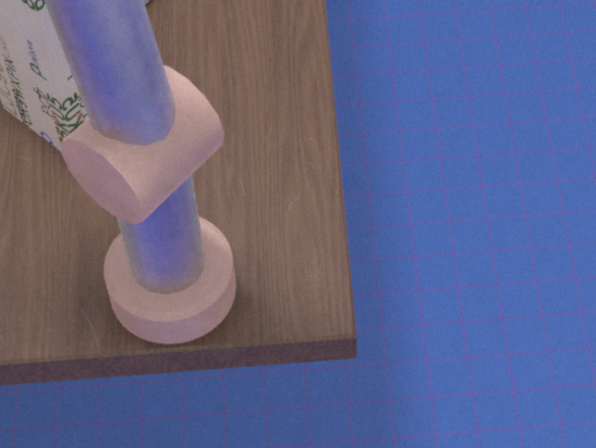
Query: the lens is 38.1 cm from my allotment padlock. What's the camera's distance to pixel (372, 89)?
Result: Around 187.3 cm.
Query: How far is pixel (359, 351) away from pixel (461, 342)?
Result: Around 11 cm.
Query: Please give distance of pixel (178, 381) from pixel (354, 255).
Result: Around 24.4 cm.
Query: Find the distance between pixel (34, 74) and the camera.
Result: Around 95.8 cm.
